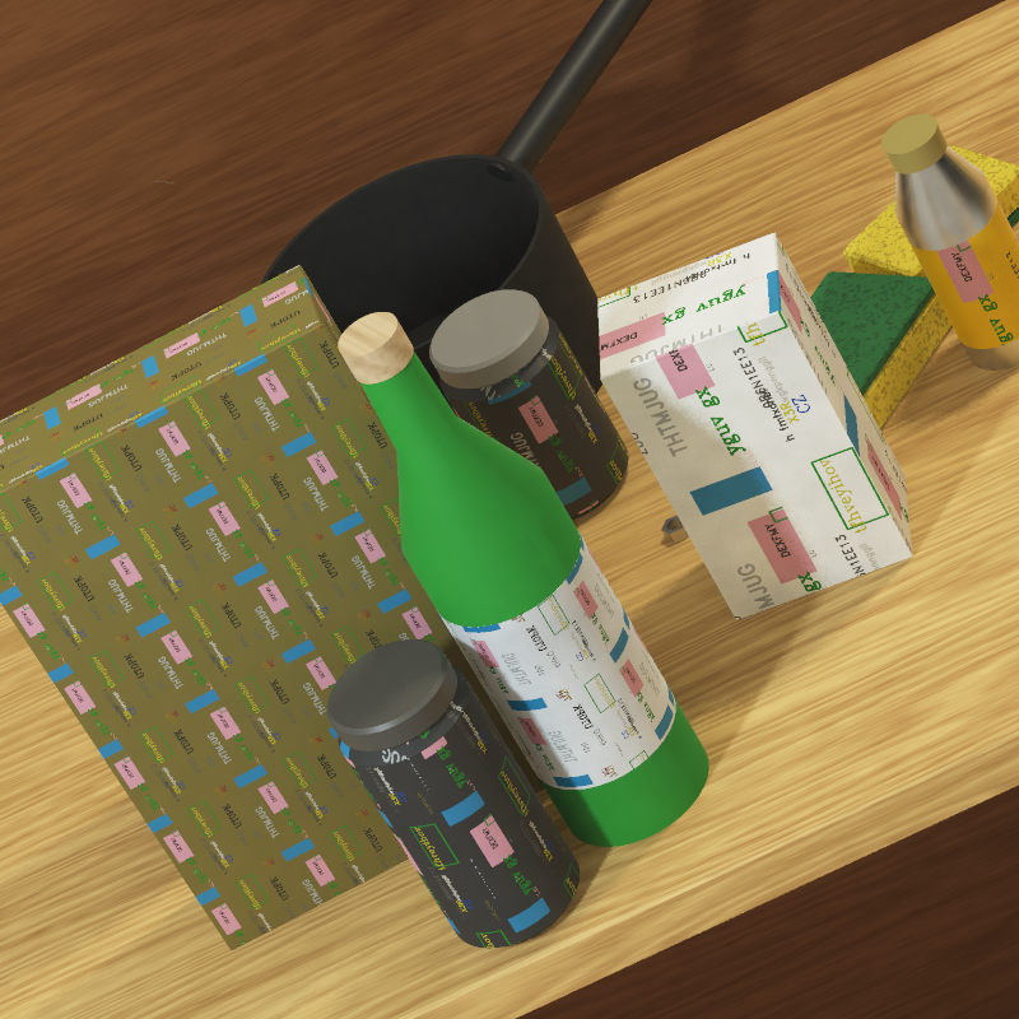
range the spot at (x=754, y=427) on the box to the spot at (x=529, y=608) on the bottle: 0.17 m
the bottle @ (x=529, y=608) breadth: 0.07 m
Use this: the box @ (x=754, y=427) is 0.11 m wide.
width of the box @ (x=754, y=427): 0.11 m
